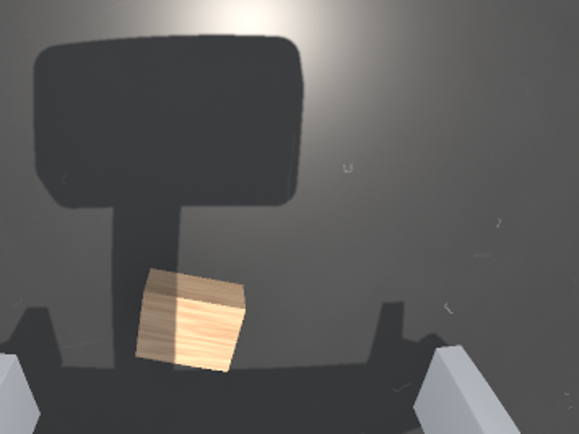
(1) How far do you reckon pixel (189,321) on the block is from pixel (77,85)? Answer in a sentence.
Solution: The vector from pixel (189,321) on the block to pixel (77,85) has a length of 71 millimetres.
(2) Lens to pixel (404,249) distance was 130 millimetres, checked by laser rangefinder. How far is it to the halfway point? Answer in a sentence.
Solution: That comes to 65 millimetres.
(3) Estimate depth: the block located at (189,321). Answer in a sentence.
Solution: The camera is separated from the block located at (189,321) by 111 millimetres.
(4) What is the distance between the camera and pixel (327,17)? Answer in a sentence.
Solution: The z-distance from the camera to pixel (327,17) is 102 millimetres.
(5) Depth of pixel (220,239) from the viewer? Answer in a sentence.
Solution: Pixel (220,239) sits 119 millimetres from the camera.
